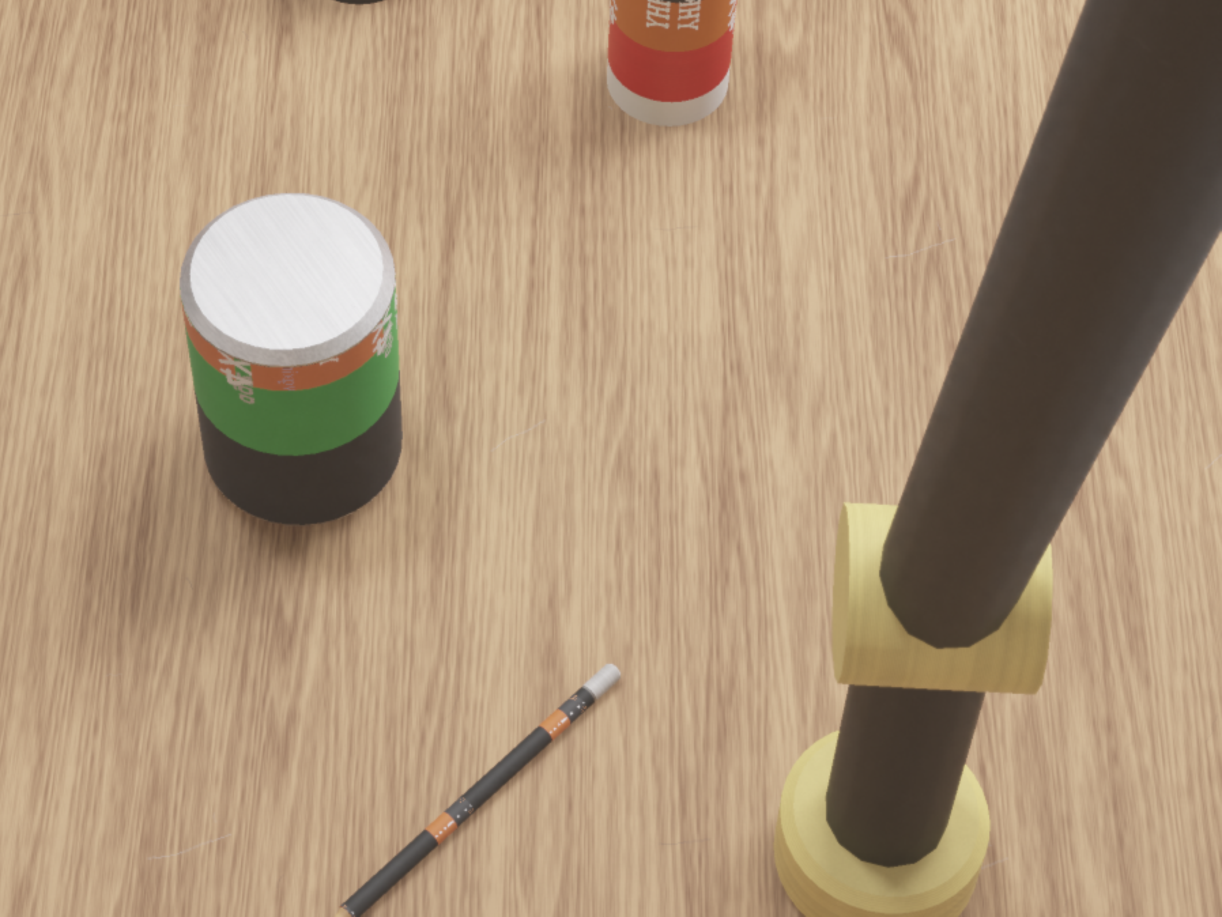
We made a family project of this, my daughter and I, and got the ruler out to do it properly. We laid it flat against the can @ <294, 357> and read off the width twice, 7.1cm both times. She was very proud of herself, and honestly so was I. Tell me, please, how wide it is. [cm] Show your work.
True span = 7.1 cm (from the question)
No estimate is needed, so the answer is 7.1 cm.
